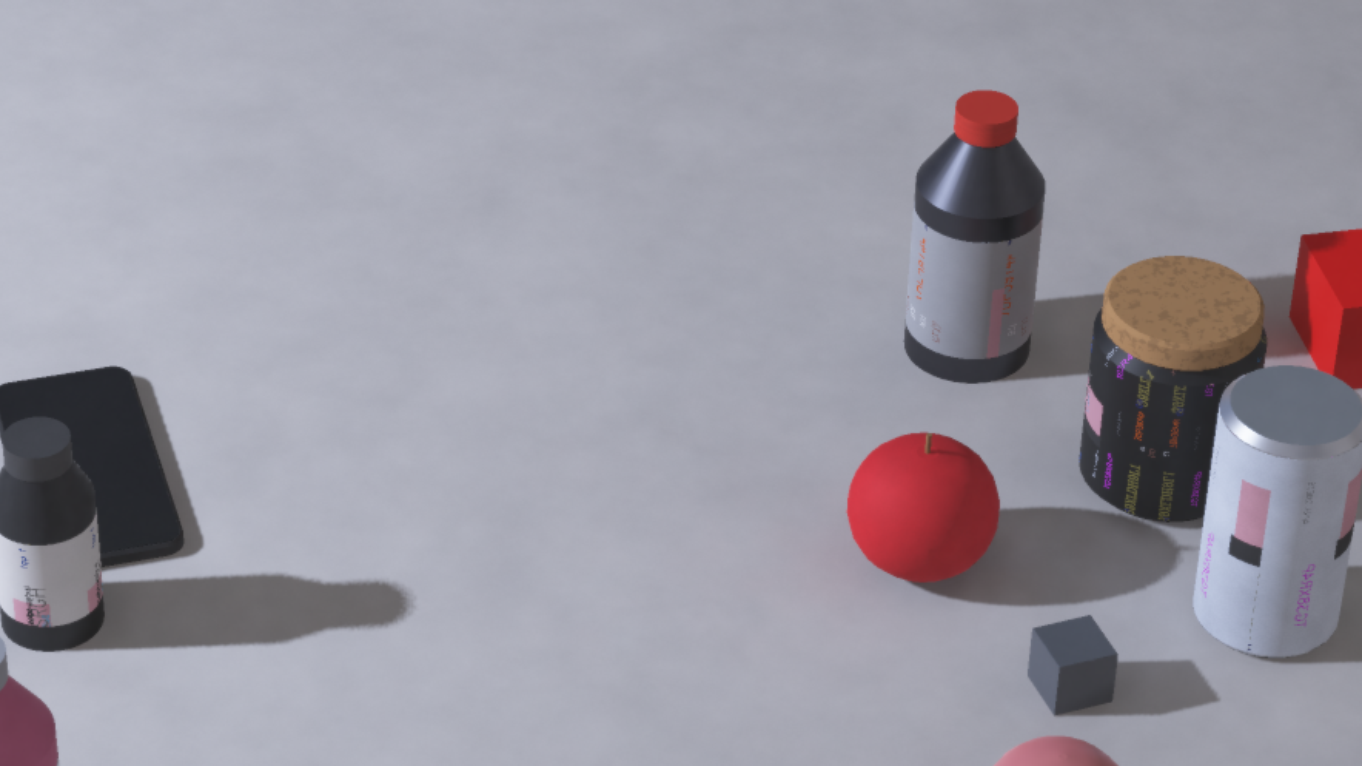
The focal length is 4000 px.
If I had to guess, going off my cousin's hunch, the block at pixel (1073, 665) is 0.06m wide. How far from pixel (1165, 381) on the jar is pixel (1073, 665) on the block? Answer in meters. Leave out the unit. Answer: 0.15
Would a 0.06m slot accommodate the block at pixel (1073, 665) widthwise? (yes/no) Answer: yes
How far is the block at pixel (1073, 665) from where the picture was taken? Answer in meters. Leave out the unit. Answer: 1.76
